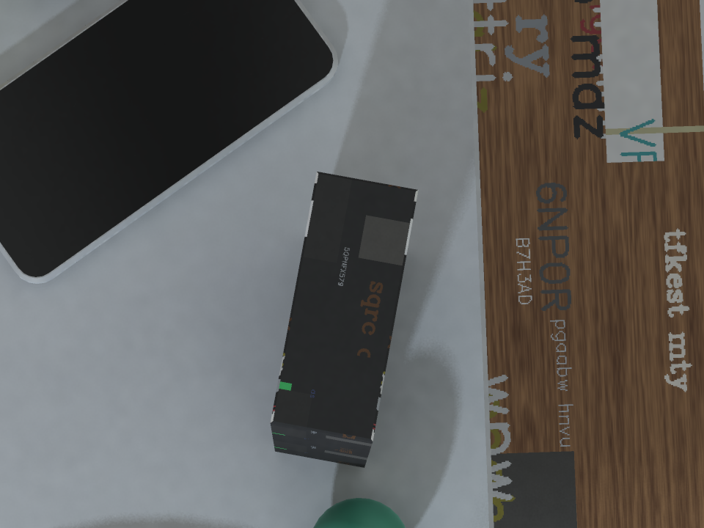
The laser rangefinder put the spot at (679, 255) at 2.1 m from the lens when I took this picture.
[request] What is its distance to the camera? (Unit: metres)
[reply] 2.1 meters.
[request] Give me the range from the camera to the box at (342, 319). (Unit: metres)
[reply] 1.21 meters.
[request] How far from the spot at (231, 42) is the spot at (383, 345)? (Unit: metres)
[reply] 0.23 meters.
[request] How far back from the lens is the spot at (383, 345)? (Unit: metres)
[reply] 1.21 meters.
